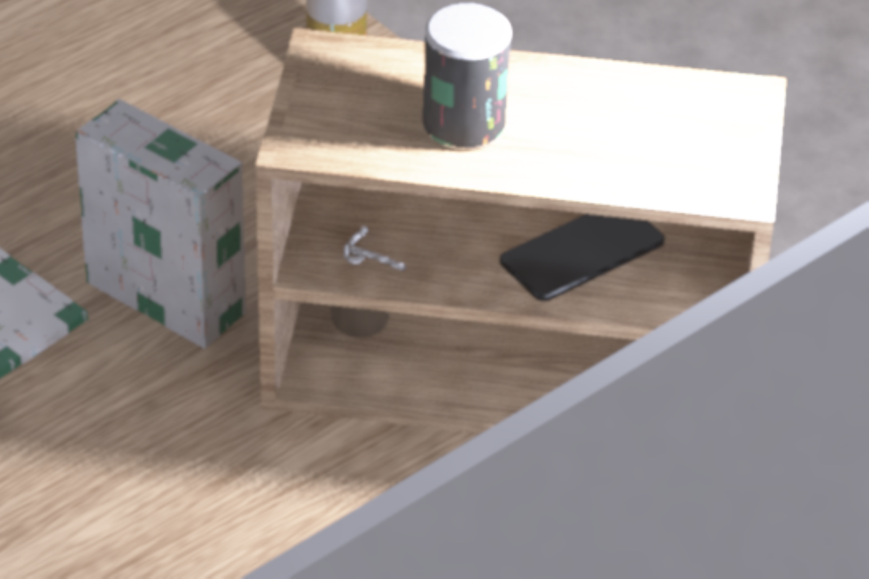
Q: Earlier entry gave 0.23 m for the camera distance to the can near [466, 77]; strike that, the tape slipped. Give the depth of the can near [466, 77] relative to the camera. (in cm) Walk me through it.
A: True size ≈ 12.6 cm
Edge pixels: (462, 149), (469, 4)
Size in the image = √((469 − 462)² + (149 − 4)²) = 145 px
Focal length ≈ 3040 px
Distance from the camera = focal length × true size ÷ size in the image = 3040 × 12.6 ÷ 145 = 264.2 cm
